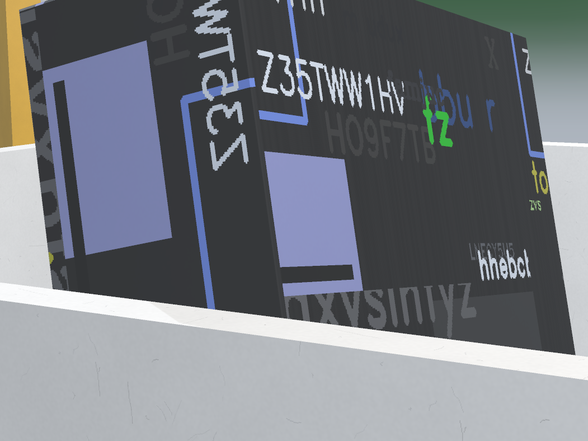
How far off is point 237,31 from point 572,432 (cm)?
About 13.3 centimeters, straight-line.
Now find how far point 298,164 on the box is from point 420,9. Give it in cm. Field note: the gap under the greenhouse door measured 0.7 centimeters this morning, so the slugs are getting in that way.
Close to 8.8 centimeters.
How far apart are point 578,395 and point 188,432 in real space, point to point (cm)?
About 6.8 centimeters.
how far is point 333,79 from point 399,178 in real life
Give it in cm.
About 3.5 centimeters, straight-line.
